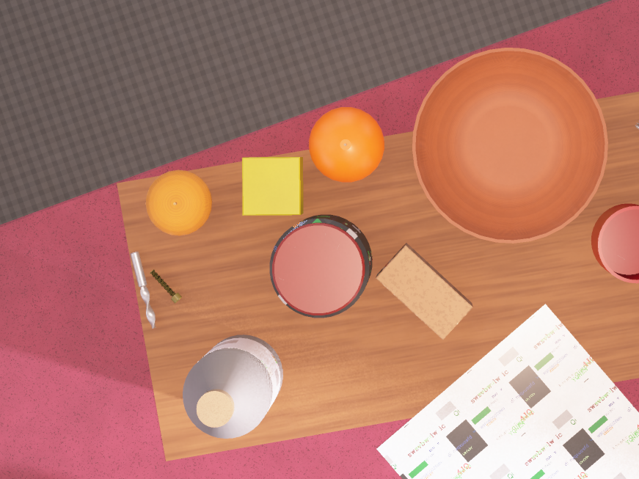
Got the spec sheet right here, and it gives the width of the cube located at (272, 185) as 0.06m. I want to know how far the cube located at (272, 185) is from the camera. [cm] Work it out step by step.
Physical size = 6.0 cm (your figure)
Opposite edges: (242, 186), (302, 186)
Size in pixels = 302 - 242 = 60 px
Focal length ≈ 2460 px
Distance = focal length · physical size / size in pixels = 2460 · 6.0 / 60 = 246.0 cm
